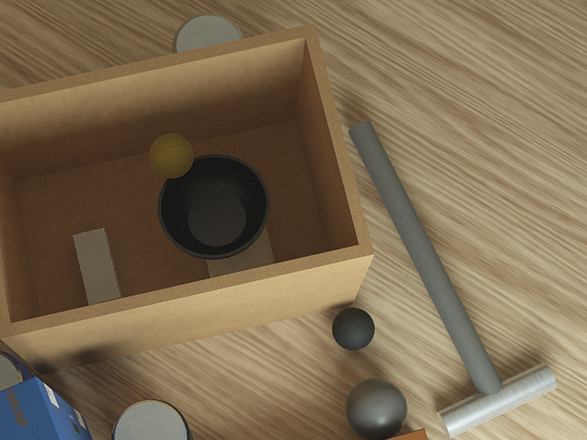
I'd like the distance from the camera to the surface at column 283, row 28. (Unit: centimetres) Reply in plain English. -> The camera sees the surface at column 283, row 28 at a depth of 132.9 cm.
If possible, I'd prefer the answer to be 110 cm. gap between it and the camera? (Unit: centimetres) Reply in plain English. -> The depth at the surface at column 283, row 28 is 132.9 cm.
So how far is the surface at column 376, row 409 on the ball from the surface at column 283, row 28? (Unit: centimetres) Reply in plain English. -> Going straight from the surface at column 376, row 409 on the ball to the surface at column 283, row 28 covers 39.7 cm.
